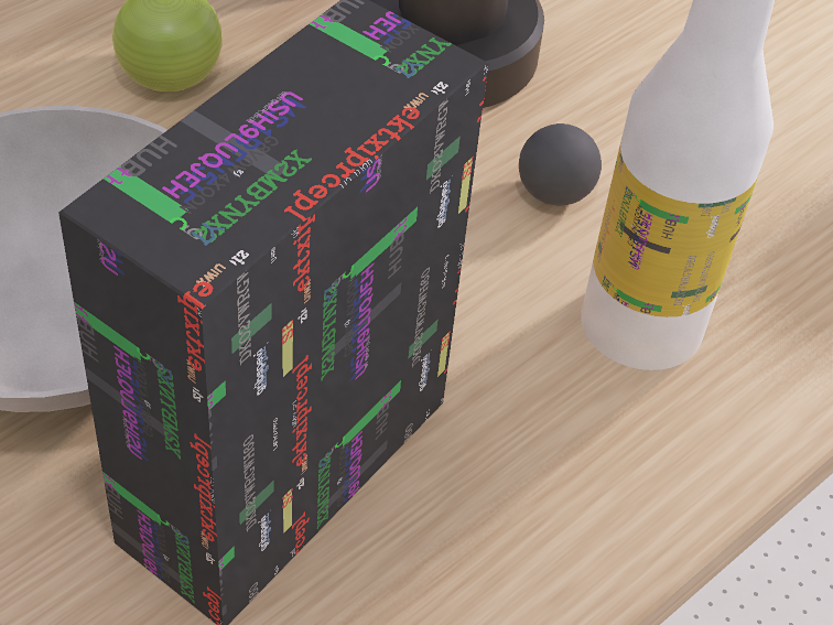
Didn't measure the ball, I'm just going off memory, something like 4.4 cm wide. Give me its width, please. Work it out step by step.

Depth ~ 75.3 cm
Endpoints: (531, 136), (589, 193)
Size in pixels = sqrt((589 - 531)**2 + (193 - 136)**2) = 81 px
Focal length ~ 1470 px
Physical size = depth * size in pixels / focal length = 75.3 * 81 / 1470 = 4.1 cm
